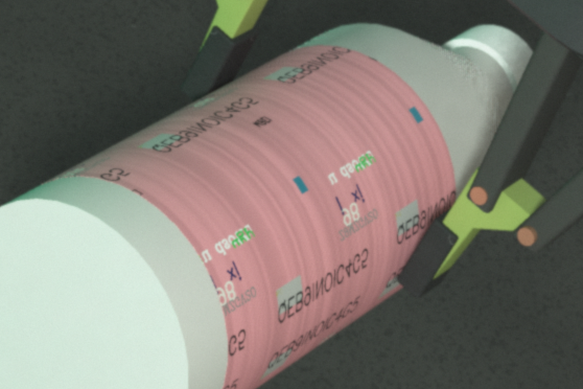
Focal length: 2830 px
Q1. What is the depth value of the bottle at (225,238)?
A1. 0.635 meters

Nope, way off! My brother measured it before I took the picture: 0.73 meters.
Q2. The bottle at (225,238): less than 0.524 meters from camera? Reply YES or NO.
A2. NO

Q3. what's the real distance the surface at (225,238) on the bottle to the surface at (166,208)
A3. 0.018 meters

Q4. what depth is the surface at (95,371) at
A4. 0.732 meters

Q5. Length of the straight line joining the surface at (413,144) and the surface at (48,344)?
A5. 0.126 meters

